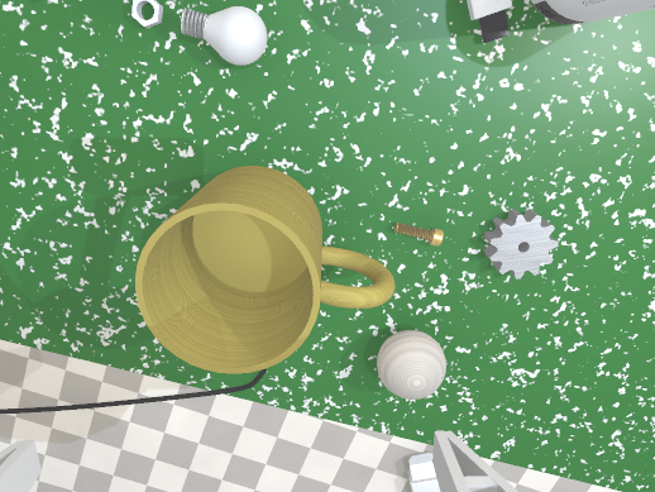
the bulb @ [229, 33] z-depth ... 0.238 metres
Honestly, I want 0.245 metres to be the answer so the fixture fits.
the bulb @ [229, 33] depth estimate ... 0.238 metres
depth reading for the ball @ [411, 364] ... 0.28 metres
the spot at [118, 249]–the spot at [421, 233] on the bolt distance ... 0.175 metres
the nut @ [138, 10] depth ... 0.255 metres
